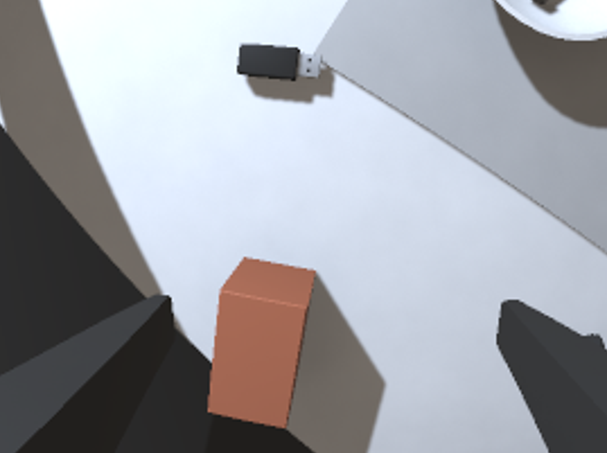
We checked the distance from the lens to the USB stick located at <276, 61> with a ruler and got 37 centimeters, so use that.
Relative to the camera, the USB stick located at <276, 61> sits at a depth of 37 centimeters.
